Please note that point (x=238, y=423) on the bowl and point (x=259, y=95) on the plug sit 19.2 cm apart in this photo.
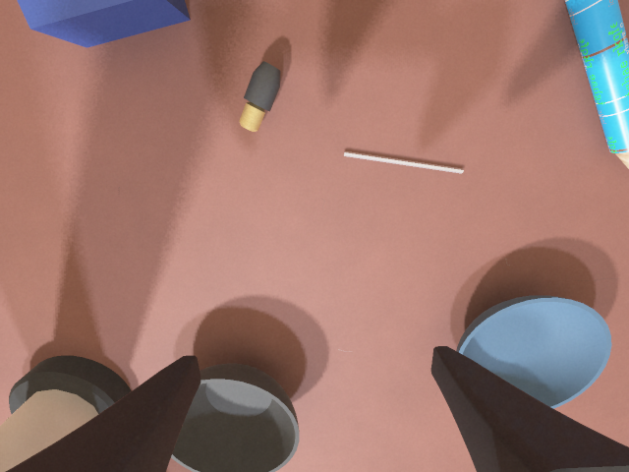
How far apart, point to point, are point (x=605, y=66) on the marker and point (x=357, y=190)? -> 10.3 cm
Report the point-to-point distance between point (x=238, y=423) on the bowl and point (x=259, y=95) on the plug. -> 19.2 cm
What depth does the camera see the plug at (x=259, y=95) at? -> 11.5 cm
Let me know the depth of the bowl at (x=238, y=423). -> 18.9 cm
